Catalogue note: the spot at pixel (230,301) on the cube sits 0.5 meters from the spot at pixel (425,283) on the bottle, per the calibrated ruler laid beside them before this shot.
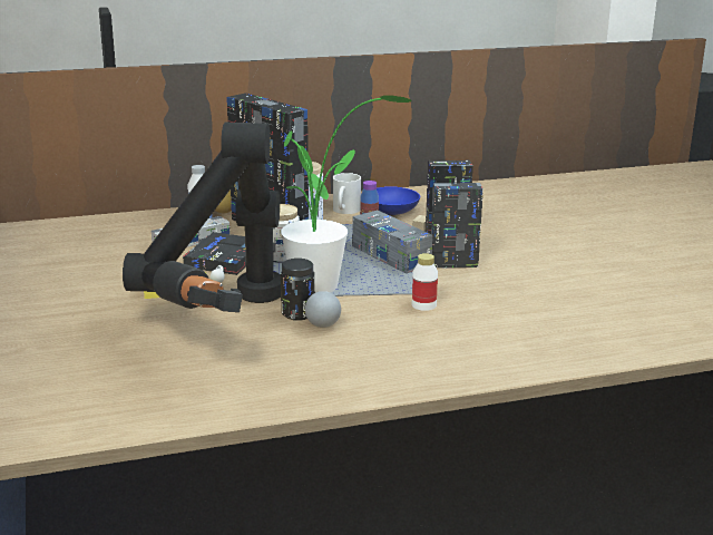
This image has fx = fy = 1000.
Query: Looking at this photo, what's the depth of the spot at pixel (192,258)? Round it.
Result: about 2.3 meters
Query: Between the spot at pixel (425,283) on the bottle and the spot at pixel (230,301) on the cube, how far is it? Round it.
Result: 0.5 meters
